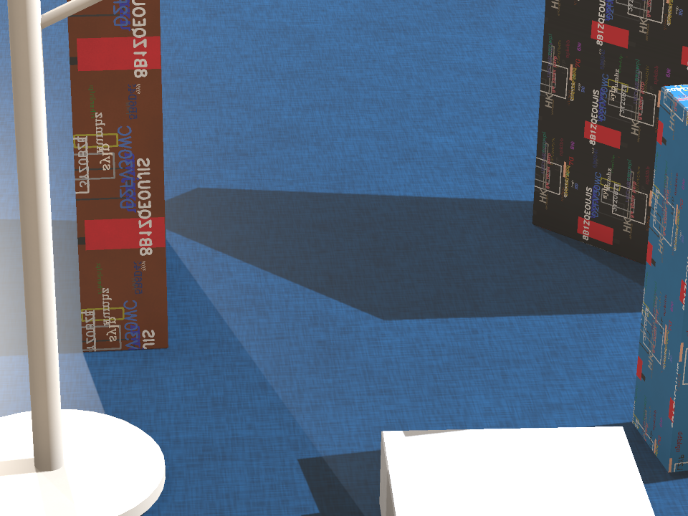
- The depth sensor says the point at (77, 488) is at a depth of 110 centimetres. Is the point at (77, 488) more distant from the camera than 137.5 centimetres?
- no
